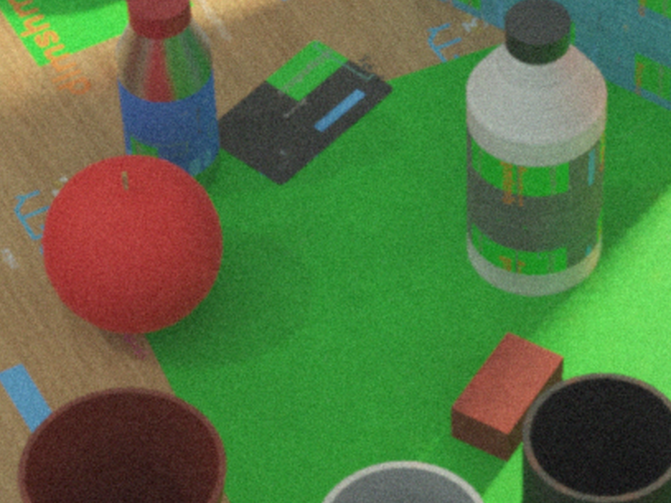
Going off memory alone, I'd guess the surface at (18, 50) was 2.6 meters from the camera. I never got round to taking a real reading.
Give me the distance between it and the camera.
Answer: About 1.8 meters.
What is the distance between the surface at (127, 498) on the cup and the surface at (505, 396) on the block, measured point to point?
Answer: Roughly 0.2 meters.
